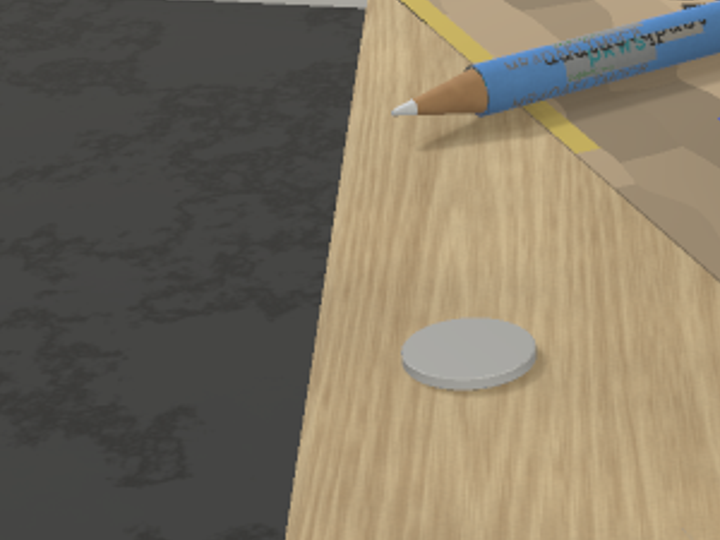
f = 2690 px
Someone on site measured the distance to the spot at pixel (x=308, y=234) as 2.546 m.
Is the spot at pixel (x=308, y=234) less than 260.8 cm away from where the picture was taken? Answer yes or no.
Yes.
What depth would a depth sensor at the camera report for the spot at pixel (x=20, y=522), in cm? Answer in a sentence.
Relative to the camera, the spot at pixel (x=20, y=522) sits at a depth of 209.5 cm.
